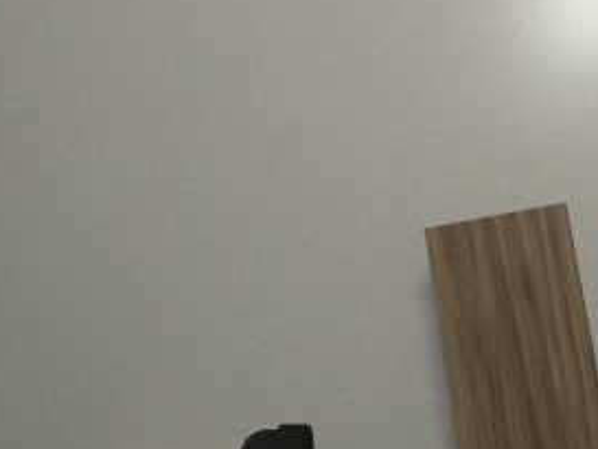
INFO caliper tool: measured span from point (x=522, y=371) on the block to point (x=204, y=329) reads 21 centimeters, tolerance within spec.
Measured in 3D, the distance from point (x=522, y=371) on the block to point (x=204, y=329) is 21 centimeters.
